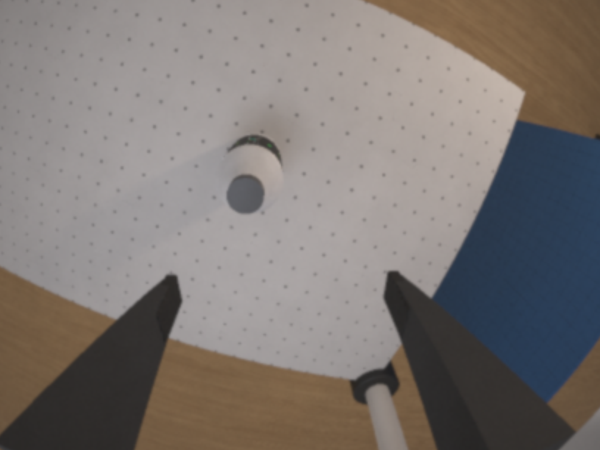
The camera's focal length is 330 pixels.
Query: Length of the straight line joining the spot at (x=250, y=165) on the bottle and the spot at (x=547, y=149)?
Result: Approximately 580mm.
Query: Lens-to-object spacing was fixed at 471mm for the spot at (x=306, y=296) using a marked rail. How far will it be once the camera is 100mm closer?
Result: 371mm.
